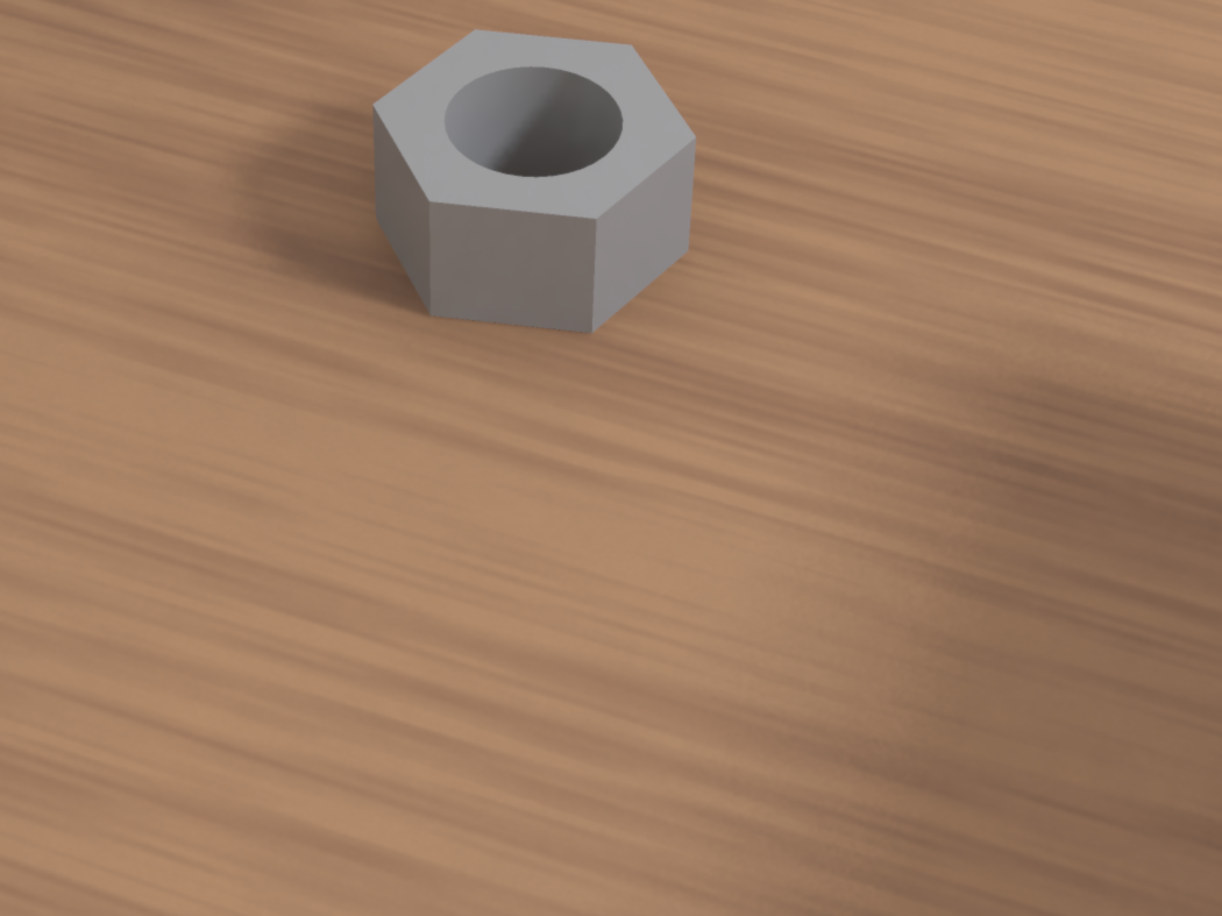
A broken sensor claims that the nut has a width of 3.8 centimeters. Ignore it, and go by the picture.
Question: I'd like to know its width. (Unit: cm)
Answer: 4.4 centimeters

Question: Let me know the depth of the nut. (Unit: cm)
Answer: 39.3 centimeters

